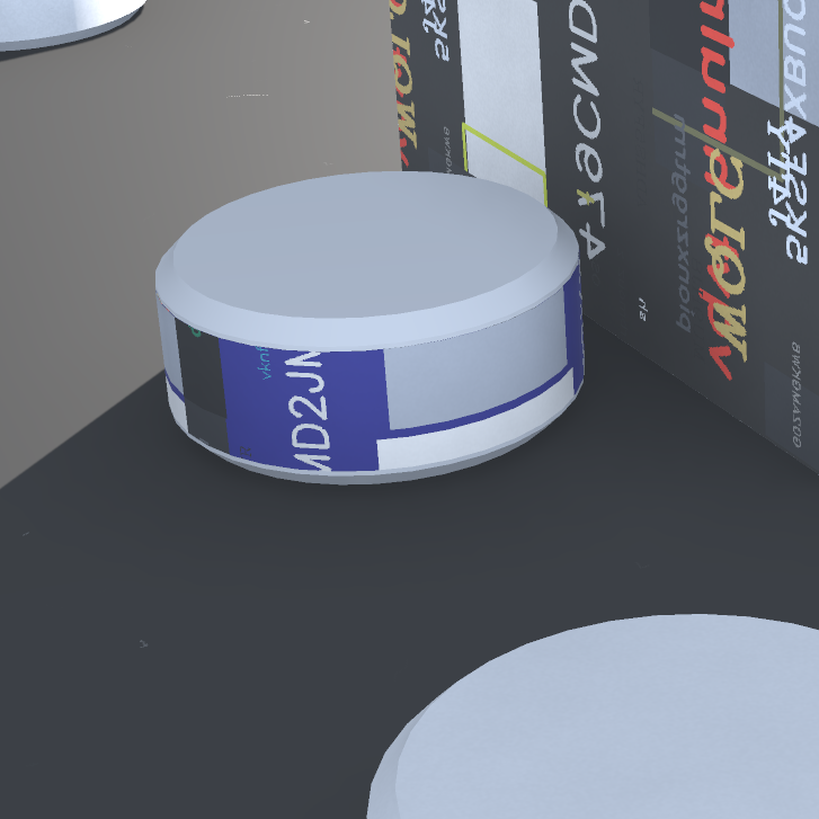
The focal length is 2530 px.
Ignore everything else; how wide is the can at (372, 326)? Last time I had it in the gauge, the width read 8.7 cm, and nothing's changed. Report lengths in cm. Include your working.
Actual span ≈ 8.7 cm (your figure)
So the width is 8.7 cm.
